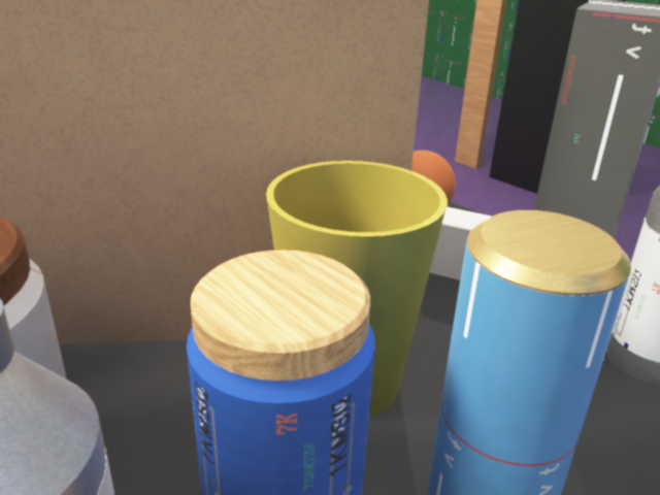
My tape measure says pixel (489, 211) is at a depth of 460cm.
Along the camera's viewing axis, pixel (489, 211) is 460cm out.
